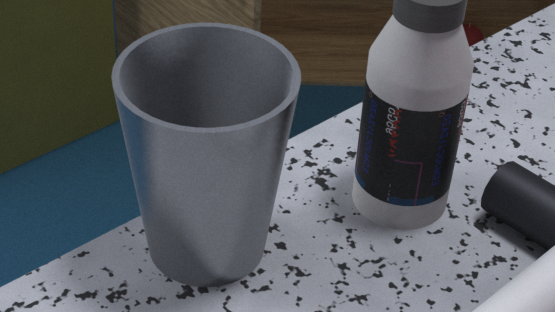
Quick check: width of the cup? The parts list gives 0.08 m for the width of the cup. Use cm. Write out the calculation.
Physical span = 8.0 cm (your figure)
There's nothing to calculate: the width is 8.0 cm.
